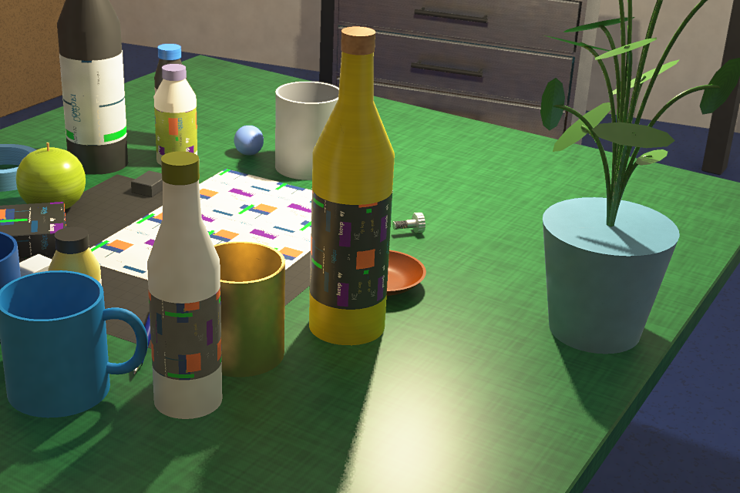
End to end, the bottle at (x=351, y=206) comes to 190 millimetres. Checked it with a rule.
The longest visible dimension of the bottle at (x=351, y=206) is 190 millimetres.
